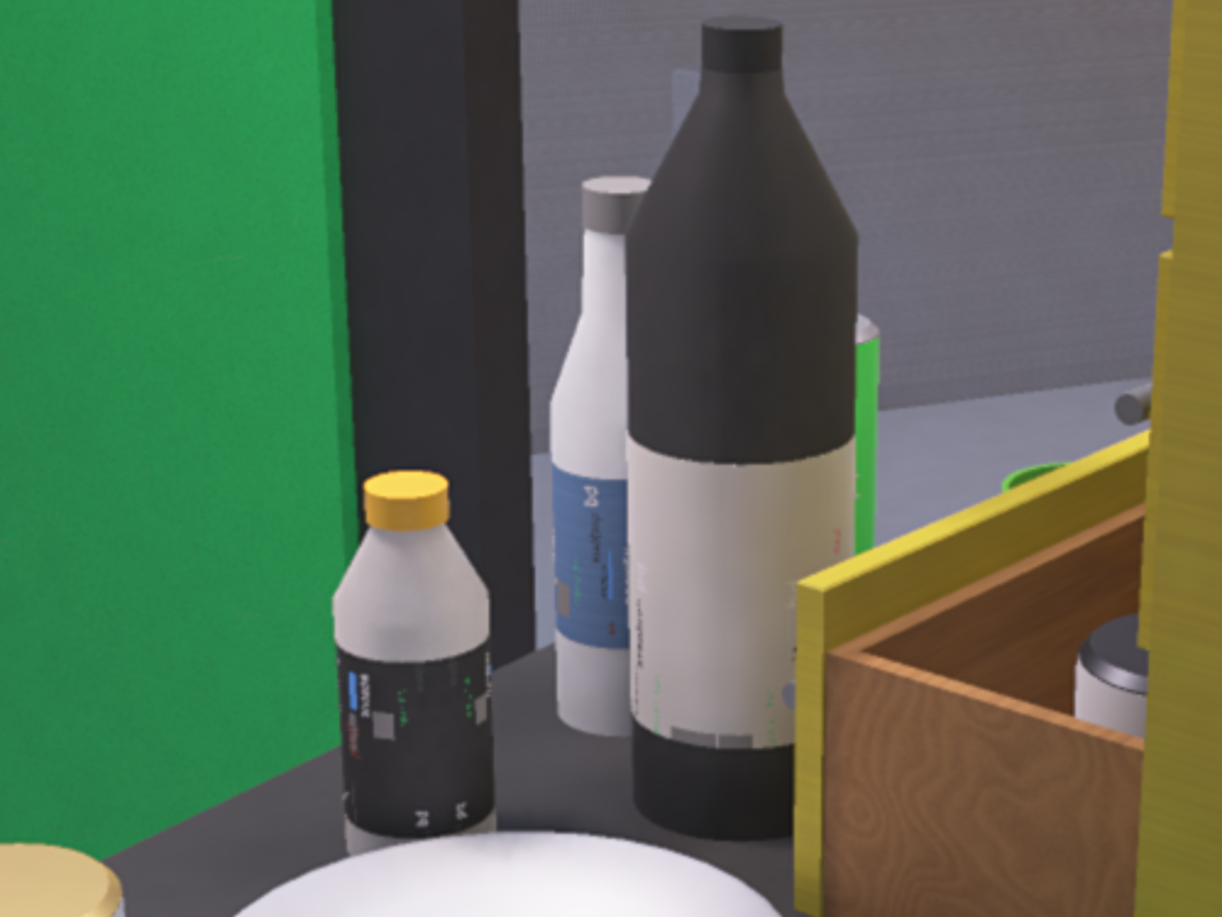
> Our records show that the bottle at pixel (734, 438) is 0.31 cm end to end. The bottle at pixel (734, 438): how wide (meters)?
0.08 m
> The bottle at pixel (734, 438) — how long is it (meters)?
It looks closer to 0.31 m, so I'd double-check that 0.31 cm.
